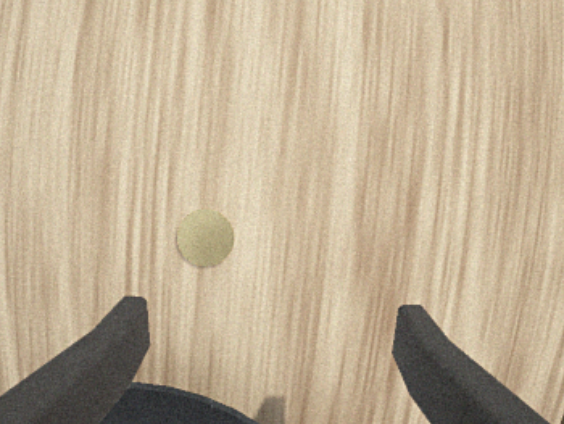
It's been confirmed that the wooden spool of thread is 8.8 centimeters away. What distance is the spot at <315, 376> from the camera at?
~22 centimeters

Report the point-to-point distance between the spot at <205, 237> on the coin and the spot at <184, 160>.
~3.5 centimeters

